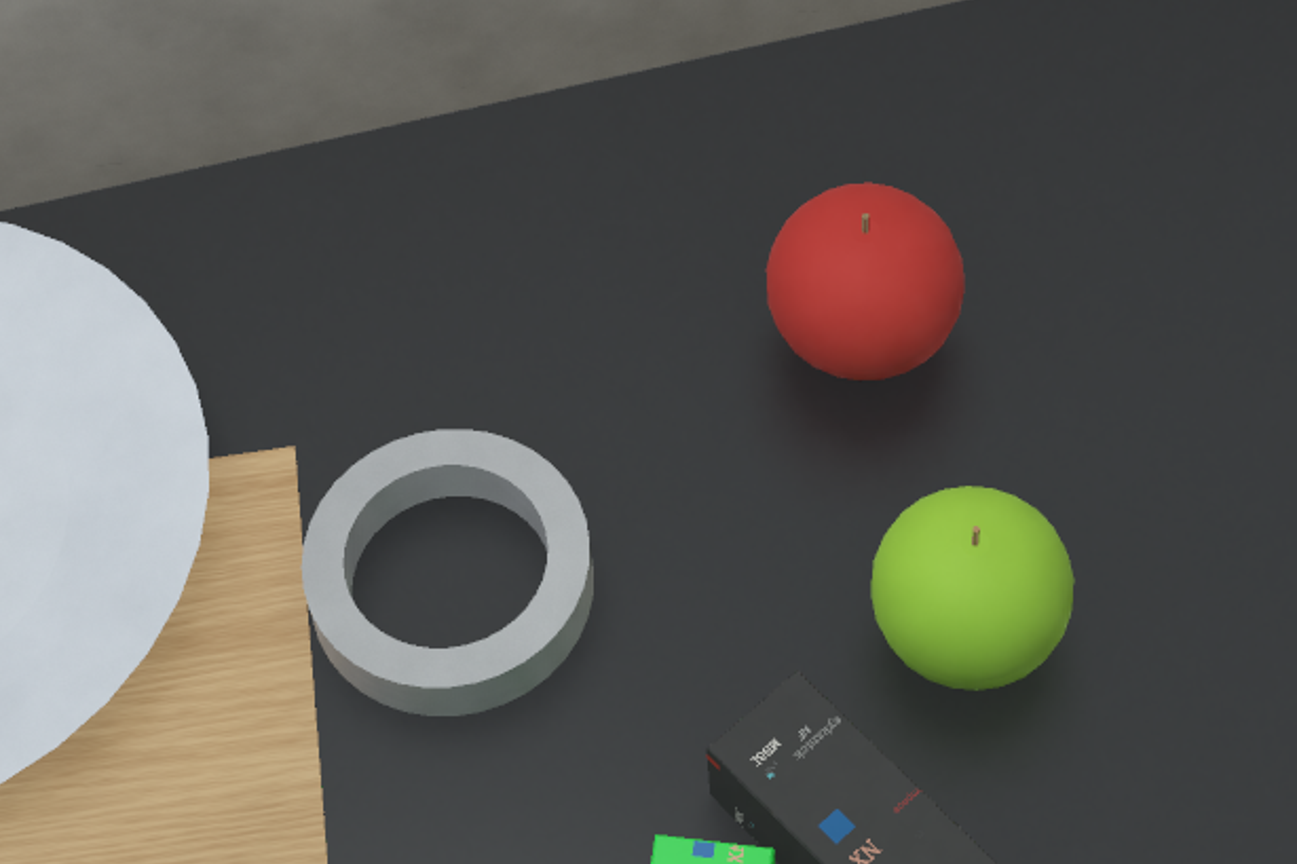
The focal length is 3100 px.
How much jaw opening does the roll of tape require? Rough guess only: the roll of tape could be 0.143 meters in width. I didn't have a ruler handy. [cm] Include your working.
Distance from the camera ≈ 114.3 cm
Edges: (307, 596), (590, 549)
Size in the image = sqrt((590 - 307)^2 + (596 - 549)^2) = 287 px
Real size = distance from the camera * size in the image / focal length = 114.3 * 287 / 3100 = 10.6 cm
